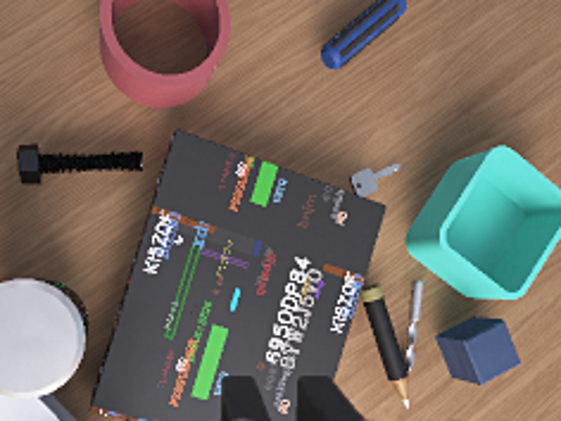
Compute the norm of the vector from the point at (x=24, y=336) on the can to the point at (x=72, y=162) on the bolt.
15.8 cm
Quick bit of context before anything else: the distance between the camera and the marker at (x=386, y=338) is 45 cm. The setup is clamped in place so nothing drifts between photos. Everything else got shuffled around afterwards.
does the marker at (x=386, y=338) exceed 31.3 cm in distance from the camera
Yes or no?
yes
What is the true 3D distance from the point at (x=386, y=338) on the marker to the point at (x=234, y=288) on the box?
13.9 cm
